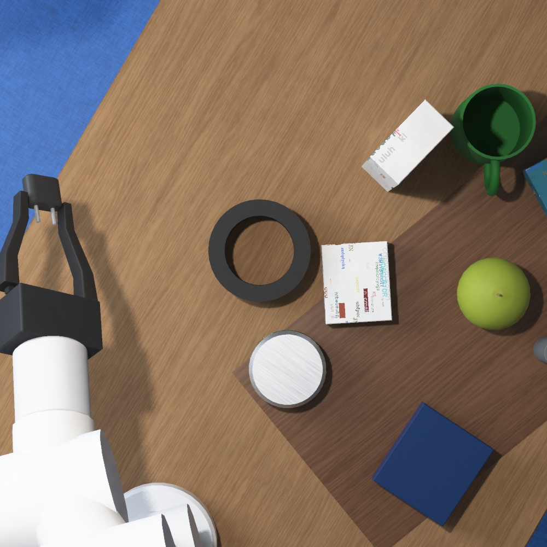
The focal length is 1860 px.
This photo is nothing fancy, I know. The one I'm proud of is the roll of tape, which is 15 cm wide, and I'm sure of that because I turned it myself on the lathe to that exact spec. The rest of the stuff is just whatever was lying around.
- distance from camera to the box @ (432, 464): 276 cm
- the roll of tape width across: 15 cm
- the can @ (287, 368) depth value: 276 cm
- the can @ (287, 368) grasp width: 11 cm
